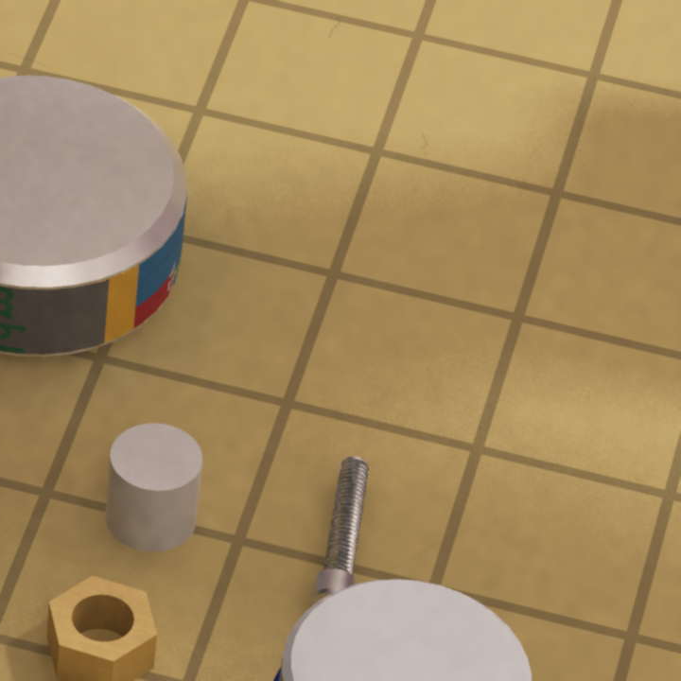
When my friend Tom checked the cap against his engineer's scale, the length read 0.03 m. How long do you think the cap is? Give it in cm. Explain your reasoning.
Actual span ≈ 3.0 cm (your figure)
Answer: 3.0 cm
